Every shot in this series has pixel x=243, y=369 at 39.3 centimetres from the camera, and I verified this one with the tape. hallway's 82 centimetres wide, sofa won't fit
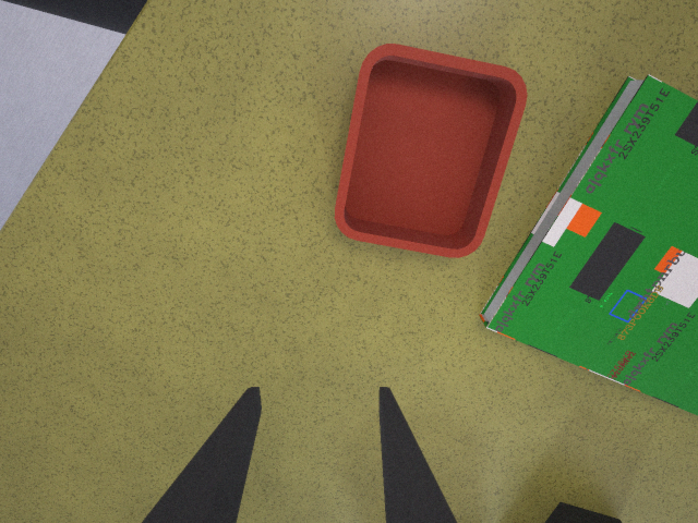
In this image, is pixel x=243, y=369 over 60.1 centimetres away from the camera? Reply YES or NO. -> NO.
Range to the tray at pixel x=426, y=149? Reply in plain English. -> The distance between the lens and the tray at pixel x=426, y=149 is 31.7 centimetres.
